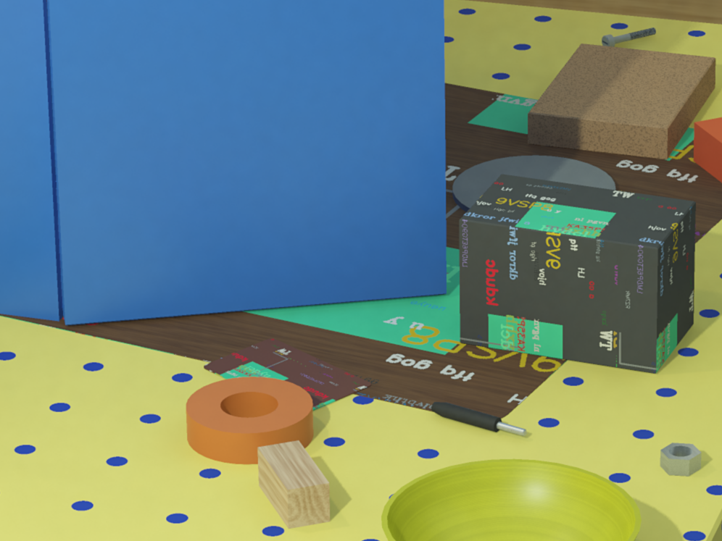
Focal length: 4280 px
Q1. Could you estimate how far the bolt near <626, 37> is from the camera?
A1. 288 cm

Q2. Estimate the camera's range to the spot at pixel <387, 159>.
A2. 248 cm

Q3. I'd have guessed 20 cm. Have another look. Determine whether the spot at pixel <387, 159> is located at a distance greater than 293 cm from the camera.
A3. no

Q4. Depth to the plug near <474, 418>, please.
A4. 236 cm

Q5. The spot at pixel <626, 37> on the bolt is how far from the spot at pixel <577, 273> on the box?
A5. 49 cm

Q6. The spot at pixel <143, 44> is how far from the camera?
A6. 243 cm

